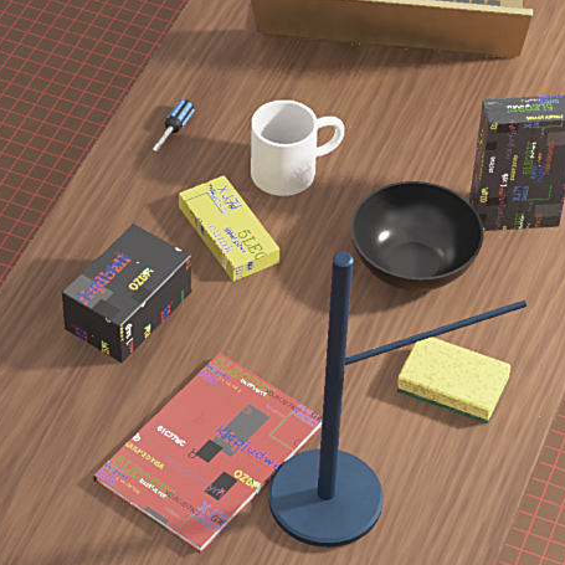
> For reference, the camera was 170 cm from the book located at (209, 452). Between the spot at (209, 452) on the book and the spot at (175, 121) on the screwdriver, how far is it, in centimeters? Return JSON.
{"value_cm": 37}
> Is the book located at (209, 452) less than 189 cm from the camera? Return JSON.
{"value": true}
